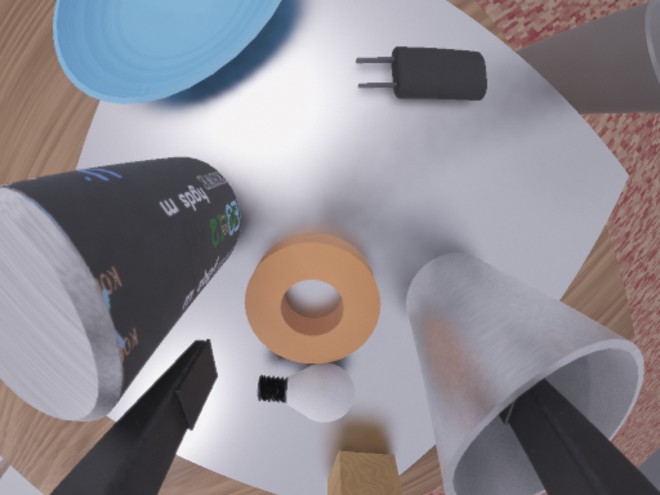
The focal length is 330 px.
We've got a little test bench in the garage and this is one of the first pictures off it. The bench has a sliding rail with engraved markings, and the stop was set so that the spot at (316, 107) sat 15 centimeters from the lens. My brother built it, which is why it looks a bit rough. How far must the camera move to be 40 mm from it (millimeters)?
110 mm
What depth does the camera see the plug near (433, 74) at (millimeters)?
130 mm
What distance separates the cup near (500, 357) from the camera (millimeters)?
79 mm
